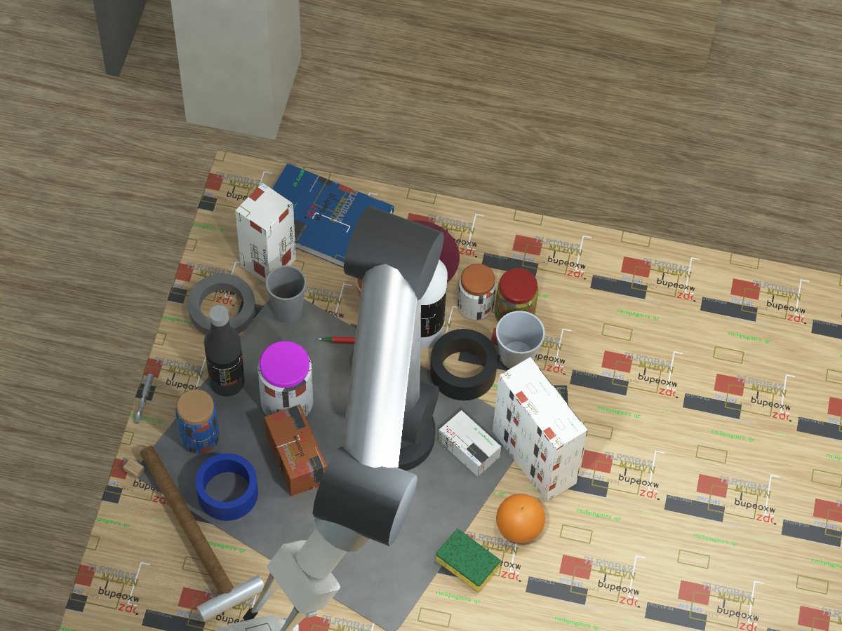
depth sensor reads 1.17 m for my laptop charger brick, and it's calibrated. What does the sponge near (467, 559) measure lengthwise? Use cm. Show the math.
Distance ~ 333.0 cm
Endpoints: (445, 543), (490, 577)
Size in the image = sqrt((490 - 445)**2 + (577 - 543)**2) = 56 px
Focal length ~ 2070 px
Physical size = distance * size in the image / focal length = 333.0 * 56 / 2070 = 9.0 cm
